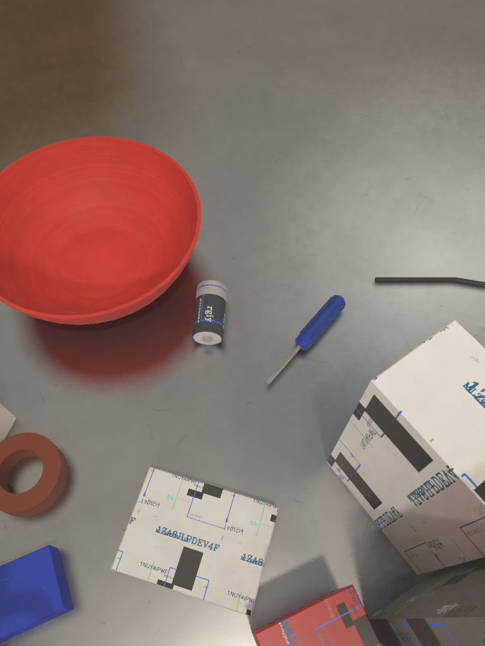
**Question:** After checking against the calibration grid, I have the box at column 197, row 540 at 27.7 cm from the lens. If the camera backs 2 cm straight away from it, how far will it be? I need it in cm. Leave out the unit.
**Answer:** 29.7

